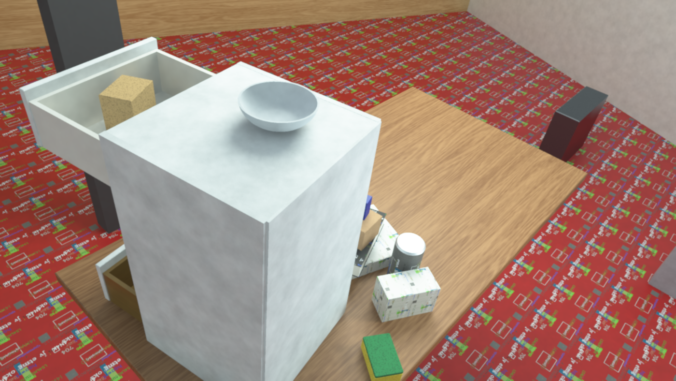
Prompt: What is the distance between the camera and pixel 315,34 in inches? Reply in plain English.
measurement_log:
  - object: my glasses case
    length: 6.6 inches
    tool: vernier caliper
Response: About 170.4 inches from the camera.

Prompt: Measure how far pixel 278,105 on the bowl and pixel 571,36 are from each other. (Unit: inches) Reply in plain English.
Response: roughly 160 inches

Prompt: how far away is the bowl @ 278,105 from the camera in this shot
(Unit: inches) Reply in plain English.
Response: I'd estimate 30.1 inches.

